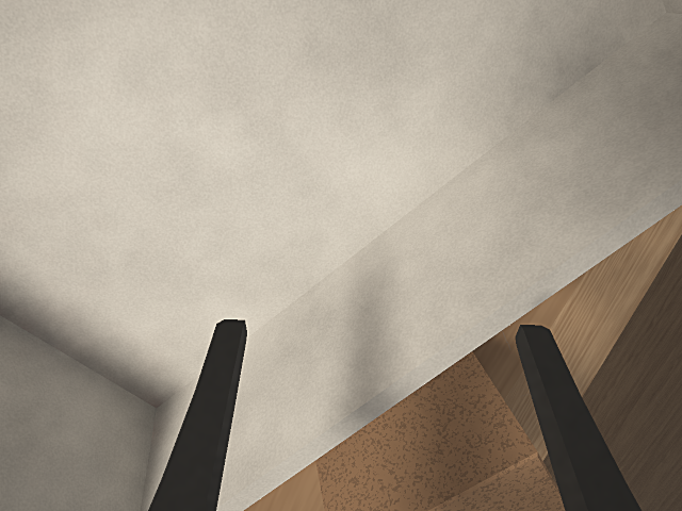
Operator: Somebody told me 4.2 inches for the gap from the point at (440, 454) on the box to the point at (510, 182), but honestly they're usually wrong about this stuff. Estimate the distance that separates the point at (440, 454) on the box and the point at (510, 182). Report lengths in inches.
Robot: 3.8
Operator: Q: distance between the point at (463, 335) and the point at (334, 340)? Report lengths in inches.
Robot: 1.9
